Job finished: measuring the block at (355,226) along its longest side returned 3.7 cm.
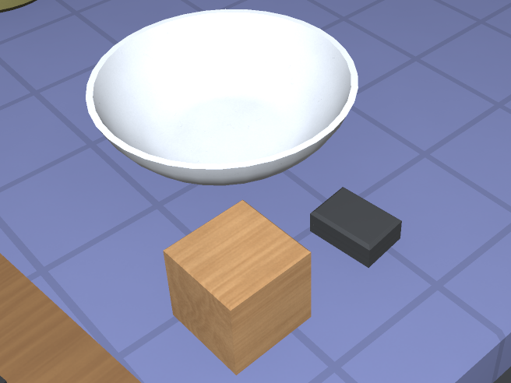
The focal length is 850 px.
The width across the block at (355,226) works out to 2.6 cm.
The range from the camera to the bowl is 47.9 cm.
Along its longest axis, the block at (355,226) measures 3.7 cm.
